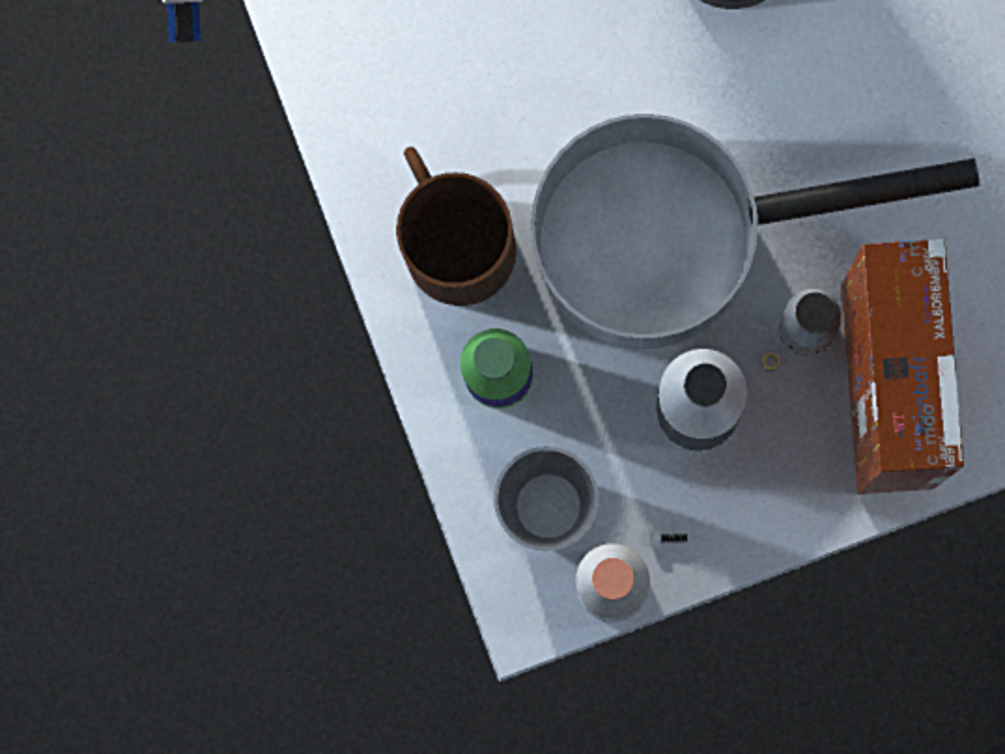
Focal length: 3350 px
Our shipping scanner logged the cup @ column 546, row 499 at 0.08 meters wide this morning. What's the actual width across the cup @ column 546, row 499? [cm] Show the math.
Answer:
True span = 8.0 cm (given)
Answer: 8.0 cm
